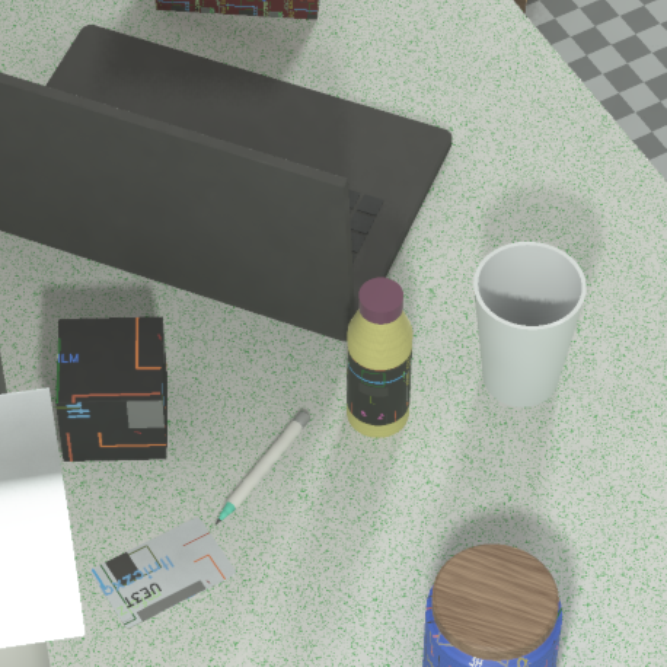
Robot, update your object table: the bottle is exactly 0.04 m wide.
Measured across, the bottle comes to 0.04 m.
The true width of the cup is 0.06 m.
